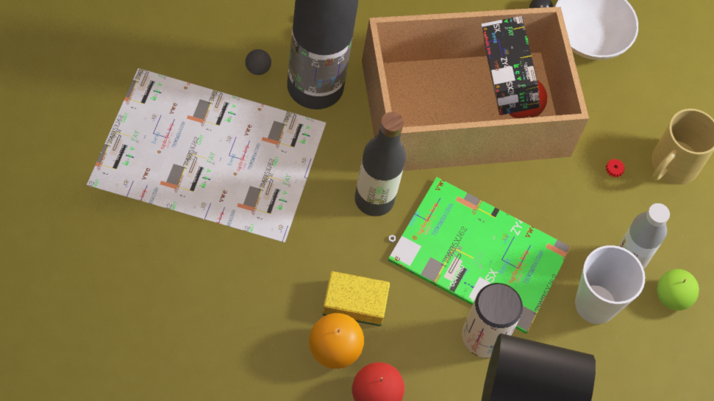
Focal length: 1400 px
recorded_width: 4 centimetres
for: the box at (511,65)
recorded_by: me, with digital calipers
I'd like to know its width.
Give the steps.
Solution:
Actual size ≈ 4.0 cm (from the question)
No estimate is needed, so the answer is 4.0 cm.
